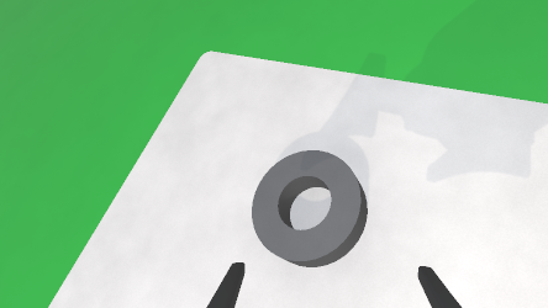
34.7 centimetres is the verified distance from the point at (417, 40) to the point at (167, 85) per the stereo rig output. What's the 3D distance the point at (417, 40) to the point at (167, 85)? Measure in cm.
The 3D distance between the point at (417, 40) and the point at (167, 85) comes to 34.7 centimetres.
